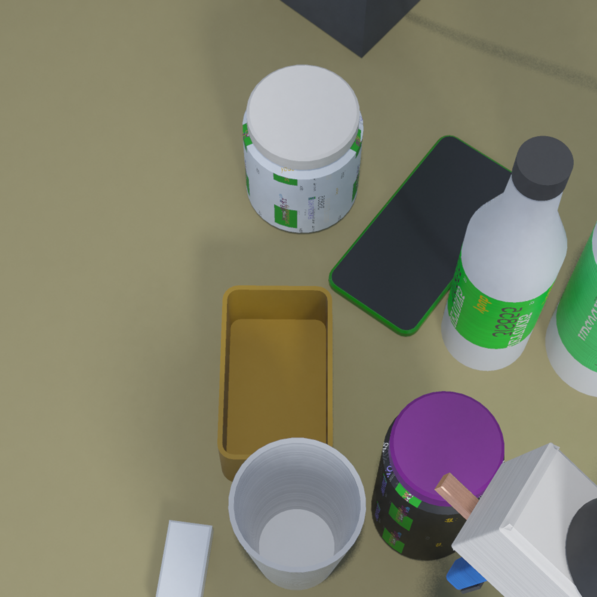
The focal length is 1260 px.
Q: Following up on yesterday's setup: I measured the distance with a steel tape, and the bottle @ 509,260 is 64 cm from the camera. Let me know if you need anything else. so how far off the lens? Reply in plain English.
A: Using the given value, 64 cm.
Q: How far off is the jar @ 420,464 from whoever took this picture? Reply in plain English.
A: 61 cm from the camera.
